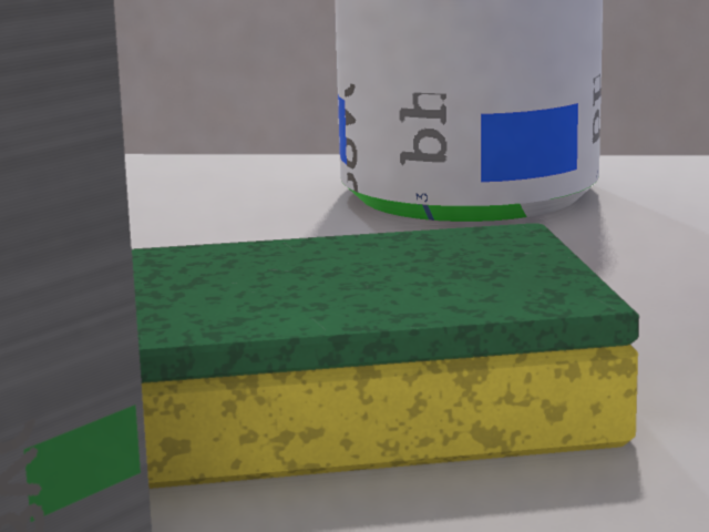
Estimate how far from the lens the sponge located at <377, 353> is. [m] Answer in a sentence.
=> It's about 0.254 m away.
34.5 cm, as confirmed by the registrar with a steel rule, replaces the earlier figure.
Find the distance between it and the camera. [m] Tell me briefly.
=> 0.345 m from the camera.
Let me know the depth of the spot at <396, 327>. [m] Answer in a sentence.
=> The camera is 0.348 m from the spot at <396, 327>.
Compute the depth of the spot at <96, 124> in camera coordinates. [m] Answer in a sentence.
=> The camera is 0.286 m from the spot at <96, 124>.
